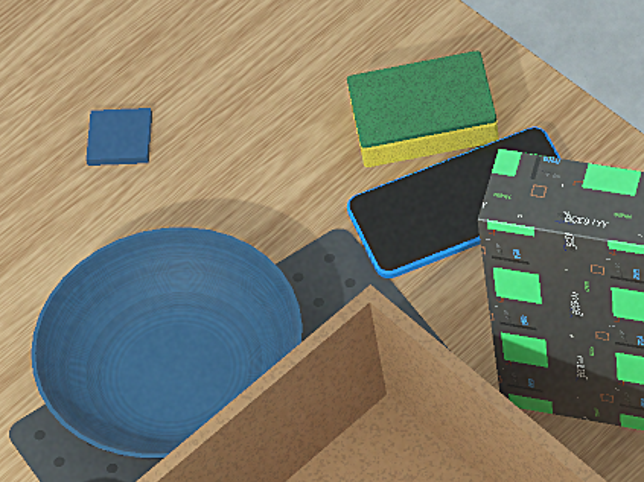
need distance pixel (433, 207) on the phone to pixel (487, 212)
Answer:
27 cm
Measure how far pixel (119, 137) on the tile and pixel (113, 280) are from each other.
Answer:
14 cm
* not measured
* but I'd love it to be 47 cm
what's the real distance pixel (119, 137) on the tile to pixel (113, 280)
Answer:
14 cm
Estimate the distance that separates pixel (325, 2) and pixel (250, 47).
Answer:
7 cm
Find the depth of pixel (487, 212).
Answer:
196 cm
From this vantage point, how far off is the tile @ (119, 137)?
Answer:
230 cm
